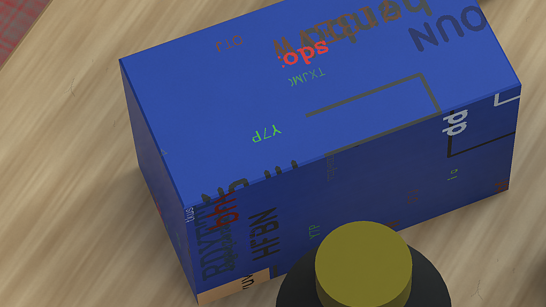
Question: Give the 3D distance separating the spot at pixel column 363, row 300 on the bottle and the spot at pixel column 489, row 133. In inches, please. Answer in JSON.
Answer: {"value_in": 4.9}

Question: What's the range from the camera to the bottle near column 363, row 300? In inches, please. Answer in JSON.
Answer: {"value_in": 25.6}

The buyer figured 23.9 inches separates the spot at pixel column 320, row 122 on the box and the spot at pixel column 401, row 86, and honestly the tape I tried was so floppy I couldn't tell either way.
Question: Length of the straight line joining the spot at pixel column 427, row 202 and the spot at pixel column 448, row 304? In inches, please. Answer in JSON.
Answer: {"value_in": 3.9}

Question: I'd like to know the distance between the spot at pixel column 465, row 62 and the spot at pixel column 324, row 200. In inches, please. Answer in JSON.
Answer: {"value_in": 2.7}

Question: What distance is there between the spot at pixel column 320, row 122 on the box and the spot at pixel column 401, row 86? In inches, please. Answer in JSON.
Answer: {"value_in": 1.2}

